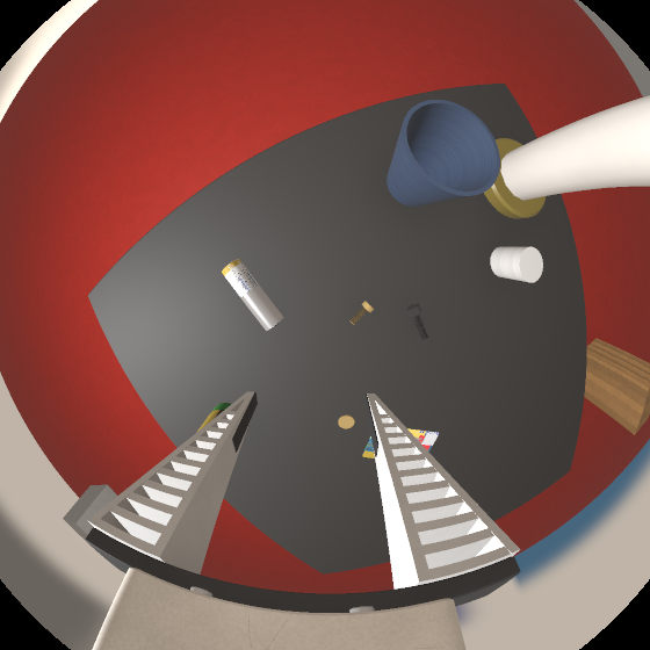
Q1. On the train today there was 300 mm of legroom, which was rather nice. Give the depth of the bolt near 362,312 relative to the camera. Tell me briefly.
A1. Maybe 235 mm.

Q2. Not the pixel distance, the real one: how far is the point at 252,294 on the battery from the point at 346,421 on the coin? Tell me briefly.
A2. approx 170 mm

